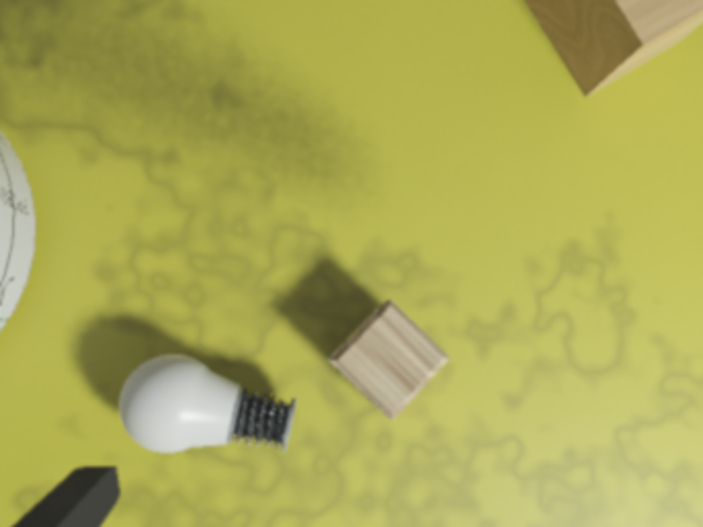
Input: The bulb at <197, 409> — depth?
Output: 0.165m
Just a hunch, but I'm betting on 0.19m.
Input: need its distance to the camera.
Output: 0.165m
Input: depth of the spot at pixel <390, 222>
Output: 0.194m
